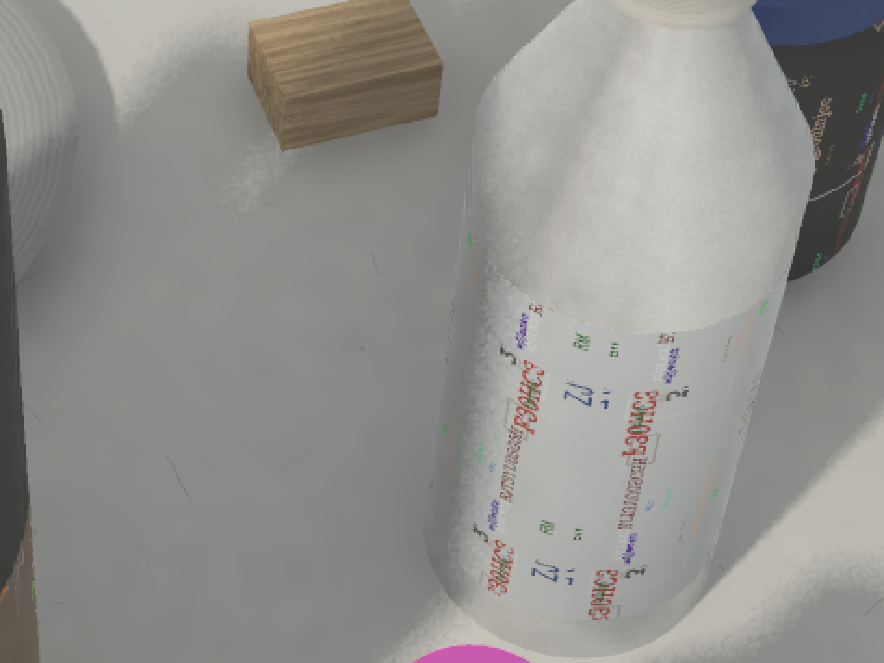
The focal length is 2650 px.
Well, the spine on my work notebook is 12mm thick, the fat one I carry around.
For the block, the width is 47mm.
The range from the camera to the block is 669mm.
